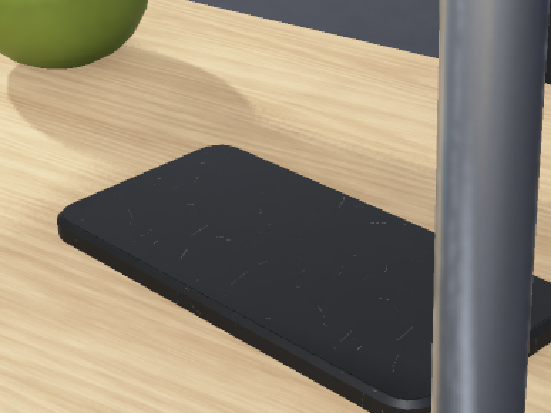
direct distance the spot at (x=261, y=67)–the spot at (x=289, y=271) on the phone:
0.174 m
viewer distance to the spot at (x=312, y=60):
0.557 m
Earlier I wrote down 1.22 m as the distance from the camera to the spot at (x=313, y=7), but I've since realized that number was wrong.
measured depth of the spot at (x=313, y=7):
1.206 m
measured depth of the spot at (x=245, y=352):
0.374 m
